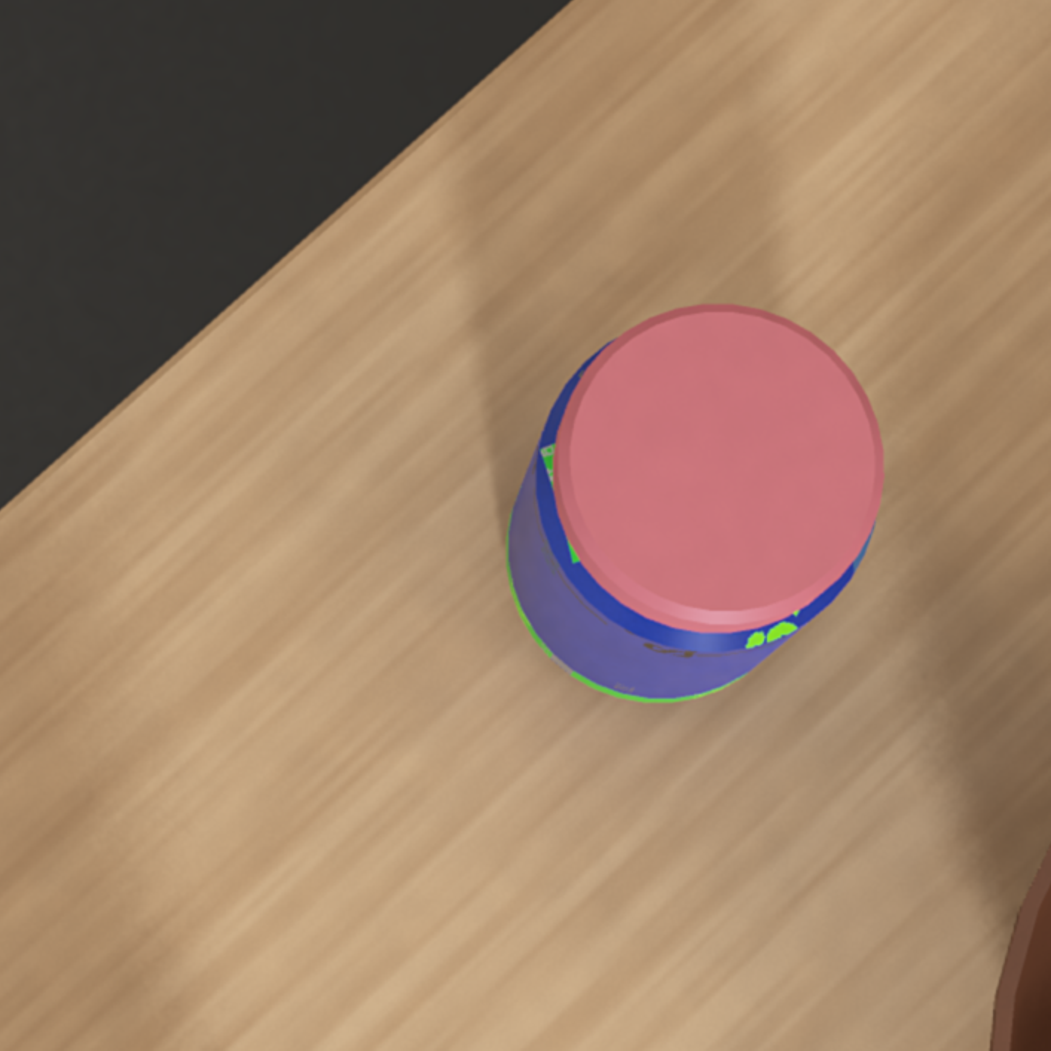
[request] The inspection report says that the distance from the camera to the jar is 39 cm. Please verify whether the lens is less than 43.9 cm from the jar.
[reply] Yes
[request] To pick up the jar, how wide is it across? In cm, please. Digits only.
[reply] 4.6
